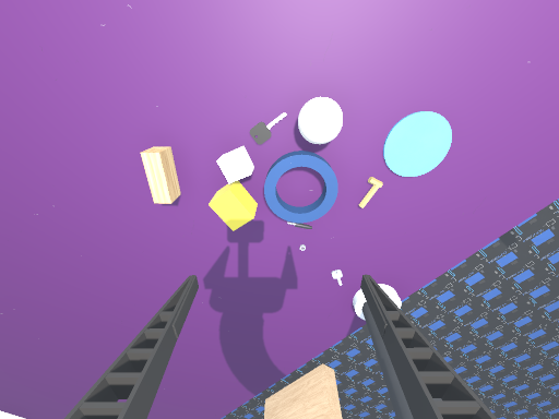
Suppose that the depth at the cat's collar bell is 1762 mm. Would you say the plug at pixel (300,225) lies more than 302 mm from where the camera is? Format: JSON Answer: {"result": true}
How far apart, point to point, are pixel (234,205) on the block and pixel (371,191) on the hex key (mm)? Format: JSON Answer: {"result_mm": 211}
